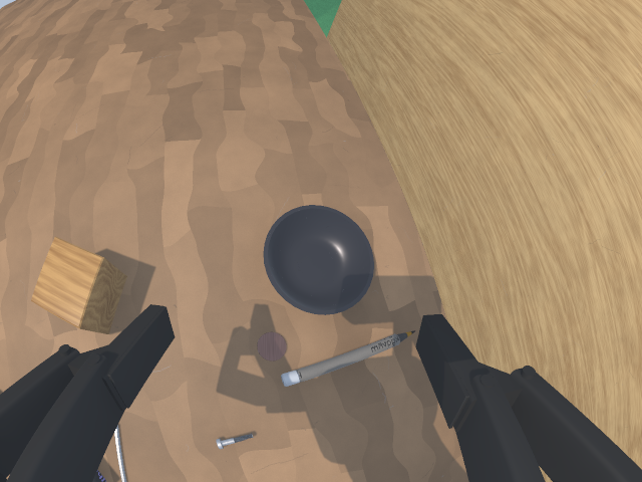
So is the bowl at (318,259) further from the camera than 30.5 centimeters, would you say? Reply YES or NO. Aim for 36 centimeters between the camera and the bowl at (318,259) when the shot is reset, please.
NO
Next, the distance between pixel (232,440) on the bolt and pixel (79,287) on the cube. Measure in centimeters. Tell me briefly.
From pixel (232,440) on the bolt to pixel (79,287) on the cube it is 13.5 centimeters.
